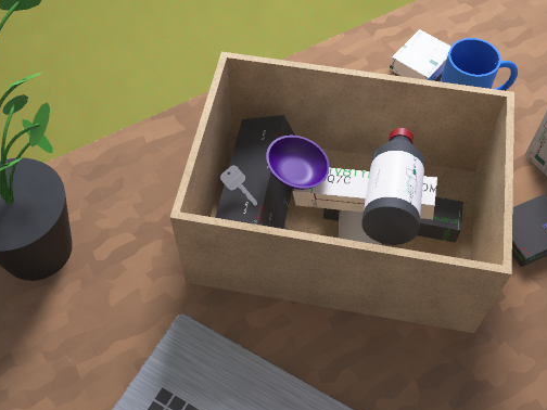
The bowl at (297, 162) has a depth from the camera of 92.7 cm.
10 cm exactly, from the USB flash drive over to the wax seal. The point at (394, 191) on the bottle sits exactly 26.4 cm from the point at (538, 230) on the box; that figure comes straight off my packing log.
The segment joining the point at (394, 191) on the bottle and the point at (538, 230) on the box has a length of 26.4 cm.
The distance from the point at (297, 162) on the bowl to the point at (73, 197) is 31.6 cm.
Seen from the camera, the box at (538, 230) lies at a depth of 90.7 cm.
